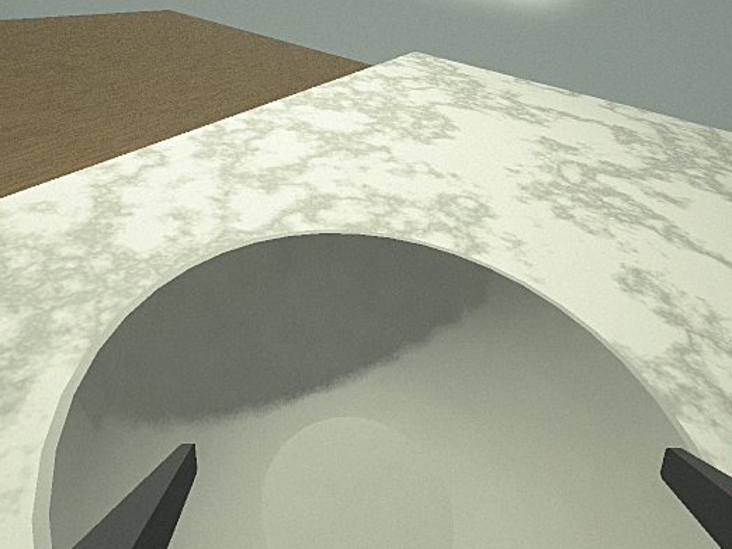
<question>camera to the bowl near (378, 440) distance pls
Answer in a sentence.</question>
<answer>The depth of the bowl near (378, 440) is 190 mm.</answer>
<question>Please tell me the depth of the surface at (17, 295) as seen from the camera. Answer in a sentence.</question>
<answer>The camera sees the surface at (17, 295) at a depth of 217 mm.</answer>
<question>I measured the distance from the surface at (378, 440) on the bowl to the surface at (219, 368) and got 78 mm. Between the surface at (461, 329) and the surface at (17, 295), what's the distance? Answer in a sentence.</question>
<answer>The straight-line distance between the surface at (461, 329) and the surface at (17, 295) is 238 mm.</answer>
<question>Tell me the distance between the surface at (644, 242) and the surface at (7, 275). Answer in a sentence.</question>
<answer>Going straight from the surface at (644, 242) to the surface at (7, 275) covers 496 mm.</answer>
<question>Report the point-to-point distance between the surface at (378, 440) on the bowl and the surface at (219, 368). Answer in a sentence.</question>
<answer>The 3D distance between the surface at (378, 440) on the bowl and the surface at (219, 368) comes to 78 mm.</answer>
